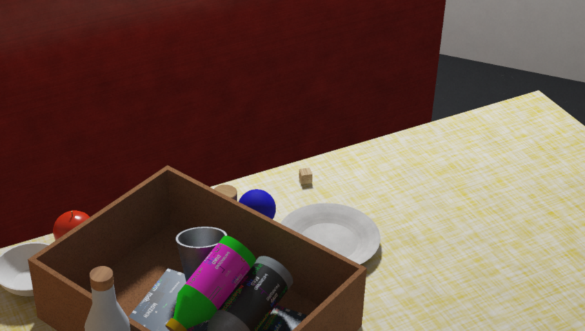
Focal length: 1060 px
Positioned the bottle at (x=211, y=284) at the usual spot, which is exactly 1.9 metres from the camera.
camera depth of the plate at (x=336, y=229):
2.3 metres
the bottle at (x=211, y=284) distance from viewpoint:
1.9 metres
